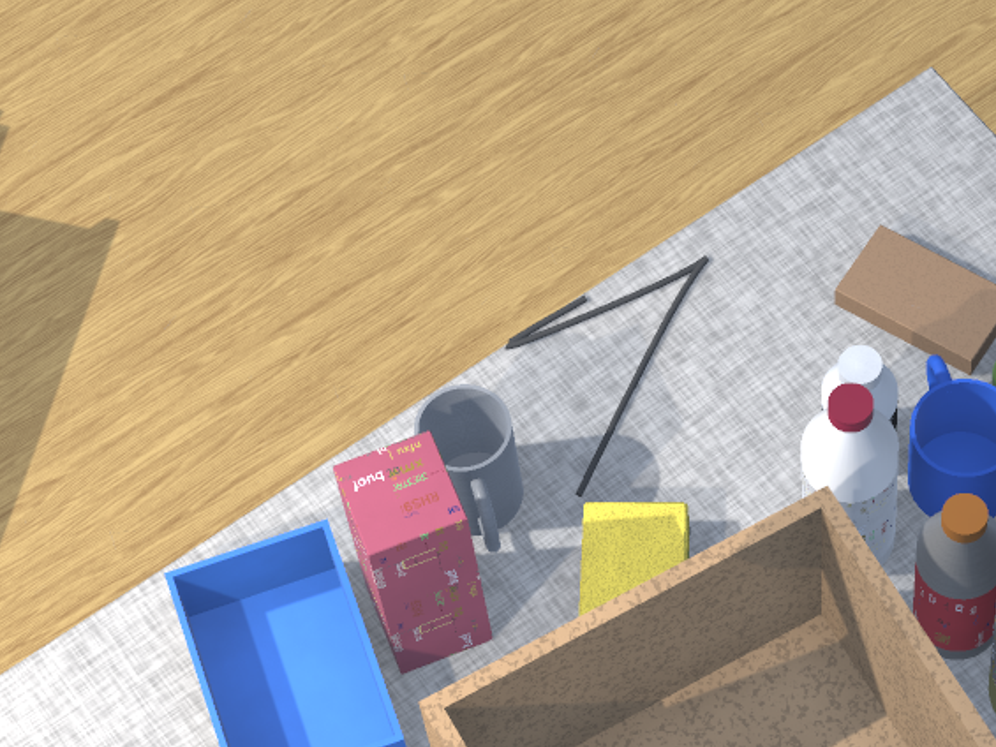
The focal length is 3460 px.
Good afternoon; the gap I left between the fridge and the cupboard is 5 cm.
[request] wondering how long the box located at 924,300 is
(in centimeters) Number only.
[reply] 11
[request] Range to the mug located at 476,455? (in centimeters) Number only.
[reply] 245
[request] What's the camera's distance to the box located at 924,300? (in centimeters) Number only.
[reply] 247
